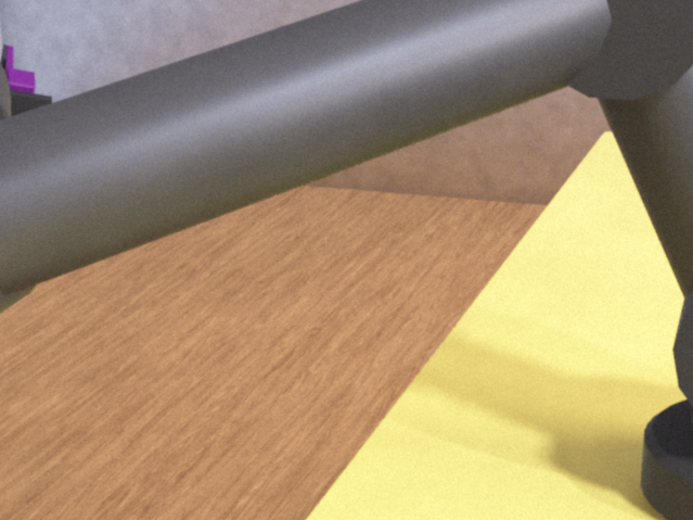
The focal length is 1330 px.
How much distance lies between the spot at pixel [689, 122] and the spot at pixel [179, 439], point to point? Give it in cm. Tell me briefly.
Roughly 211.6 cm.

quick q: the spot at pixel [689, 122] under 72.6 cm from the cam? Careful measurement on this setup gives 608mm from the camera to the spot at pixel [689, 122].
Yep

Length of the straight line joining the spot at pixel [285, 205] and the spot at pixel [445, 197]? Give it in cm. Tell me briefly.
It comes to 50 cm.

